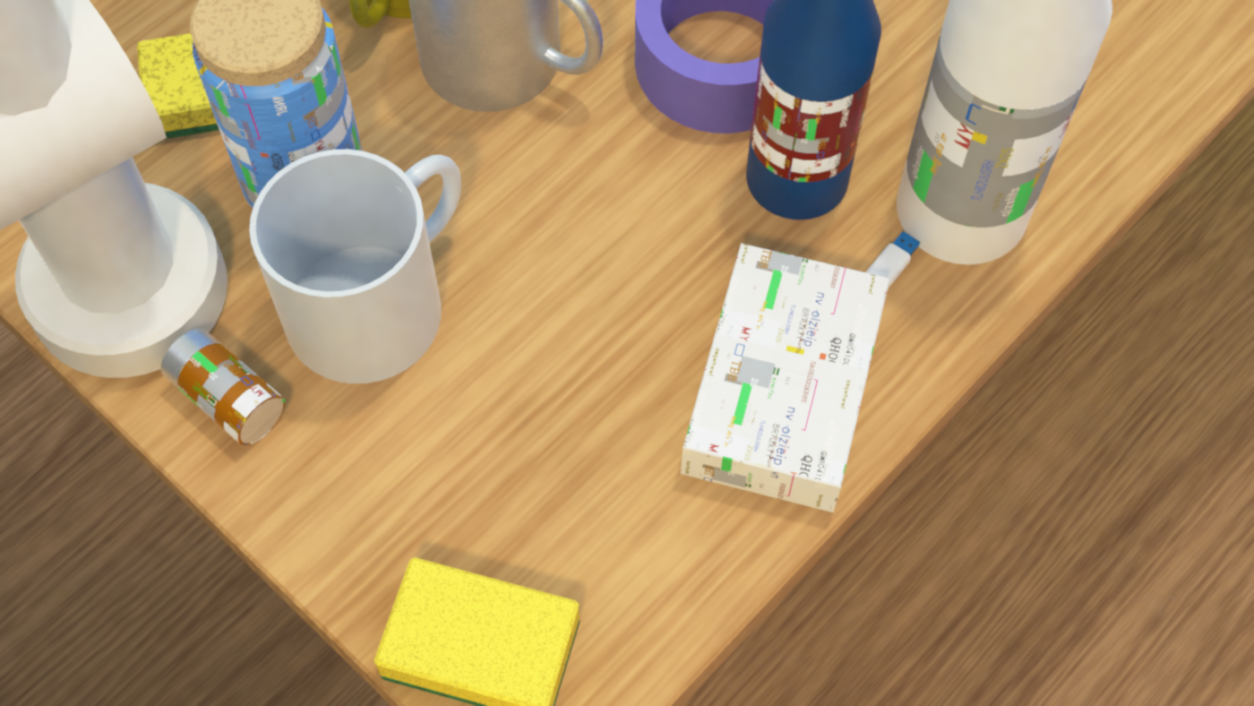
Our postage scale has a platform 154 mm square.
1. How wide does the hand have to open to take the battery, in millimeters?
Approximately 33 mm.
